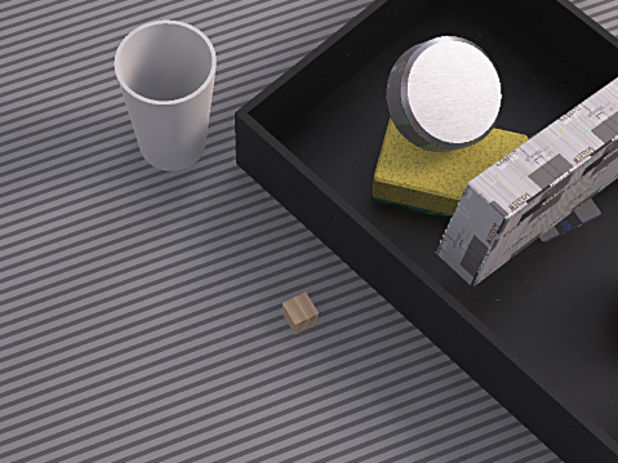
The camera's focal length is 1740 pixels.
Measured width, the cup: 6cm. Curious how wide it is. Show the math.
Real span: about 6.0 cm (your figure)
So the width is 6.0 cm.
